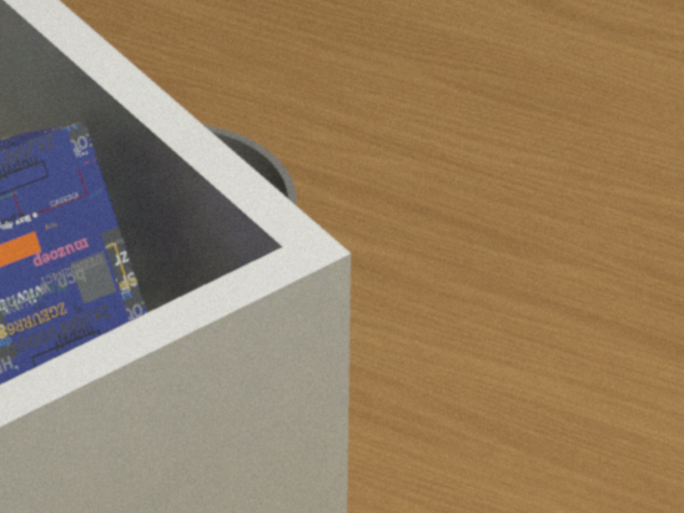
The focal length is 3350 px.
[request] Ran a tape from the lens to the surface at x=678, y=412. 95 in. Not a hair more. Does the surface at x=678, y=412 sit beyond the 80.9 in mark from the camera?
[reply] Yes.
